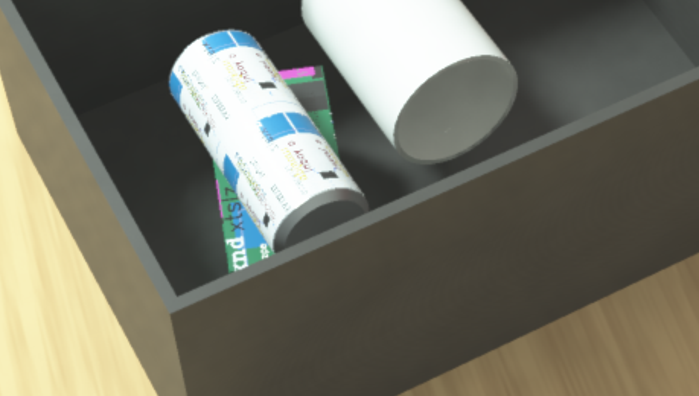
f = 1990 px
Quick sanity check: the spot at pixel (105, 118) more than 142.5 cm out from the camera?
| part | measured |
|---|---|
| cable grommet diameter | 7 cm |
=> No
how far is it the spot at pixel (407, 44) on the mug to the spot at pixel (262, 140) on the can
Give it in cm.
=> Roughly 10.7 cm
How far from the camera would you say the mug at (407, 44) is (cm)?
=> Roughly 105.5 cm
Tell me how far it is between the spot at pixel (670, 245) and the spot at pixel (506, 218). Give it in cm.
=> Roughly 14.8 cm
